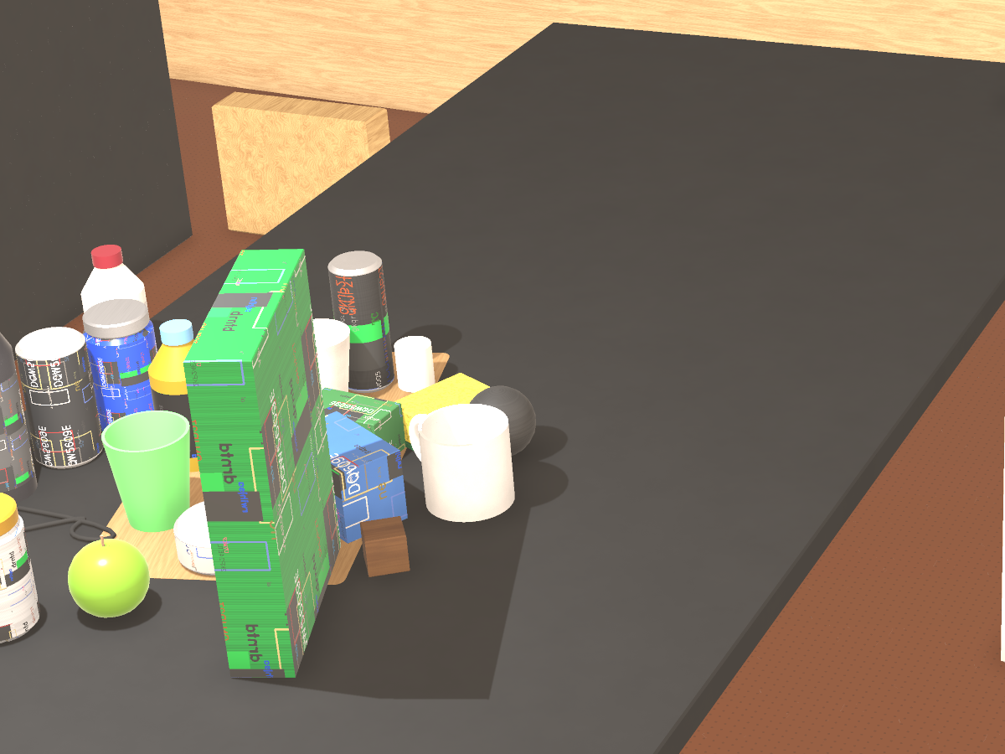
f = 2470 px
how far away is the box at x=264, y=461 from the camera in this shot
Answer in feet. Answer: I'd estimate 6.2 ft.
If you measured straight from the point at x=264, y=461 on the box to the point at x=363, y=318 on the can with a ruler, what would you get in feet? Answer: Roughly 1.7 ft in a straight line.
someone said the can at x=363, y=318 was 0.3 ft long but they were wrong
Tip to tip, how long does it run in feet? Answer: I make the can at x=363, y=318 about 0.5 ft.
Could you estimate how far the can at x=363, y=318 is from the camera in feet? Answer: Roughly 7.9 ft from the viewpoint.
